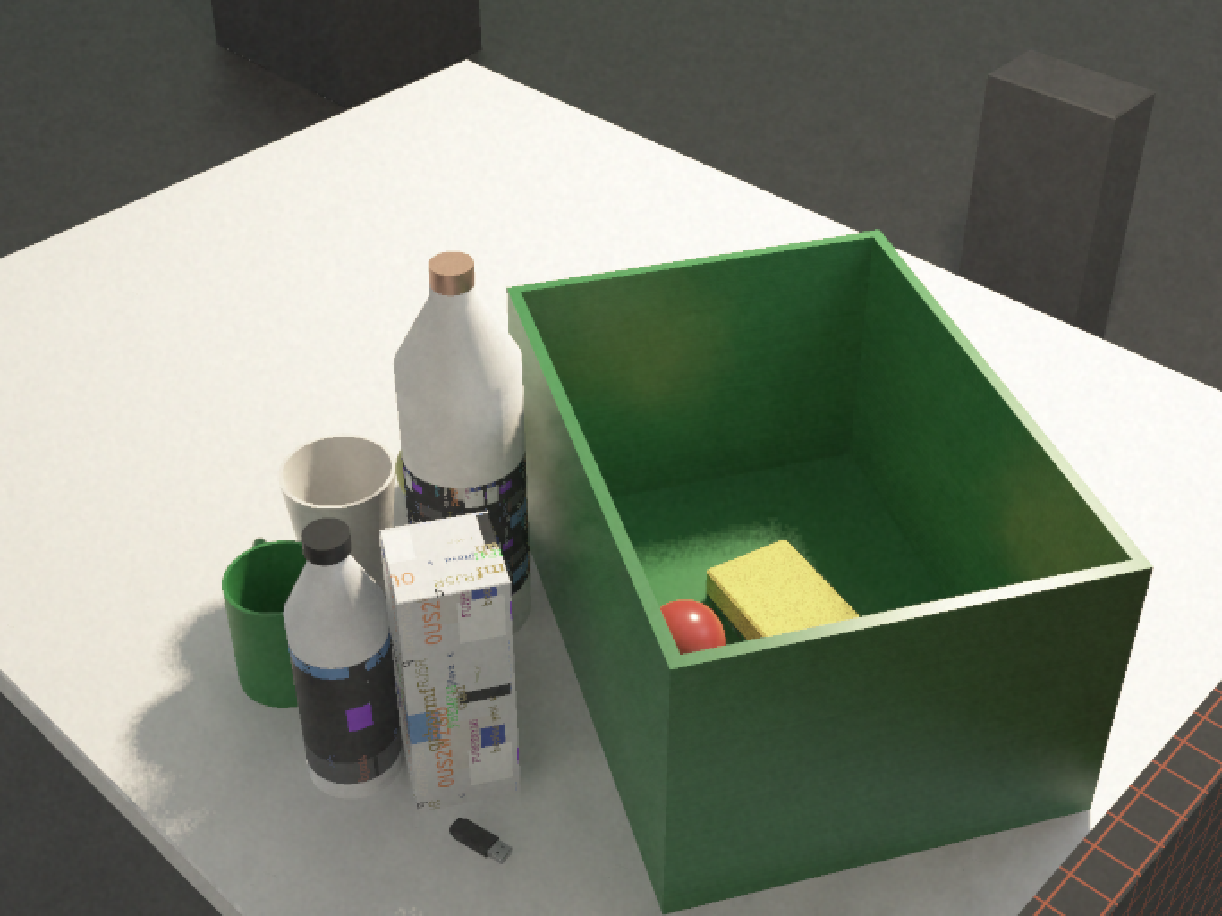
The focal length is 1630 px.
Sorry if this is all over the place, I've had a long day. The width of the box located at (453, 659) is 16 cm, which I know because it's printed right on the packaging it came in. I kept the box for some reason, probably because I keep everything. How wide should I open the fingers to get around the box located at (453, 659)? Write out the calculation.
Physical span = 16.0 cm (given)
Answer: 16.0 cm
